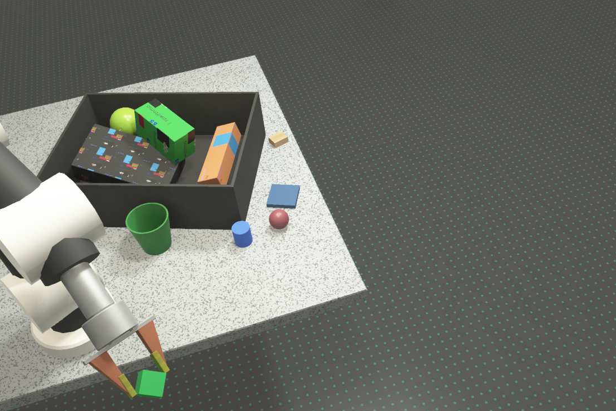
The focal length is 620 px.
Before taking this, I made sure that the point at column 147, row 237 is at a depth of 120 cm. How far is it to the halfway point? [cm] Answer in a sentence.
That comes to 60 cm.
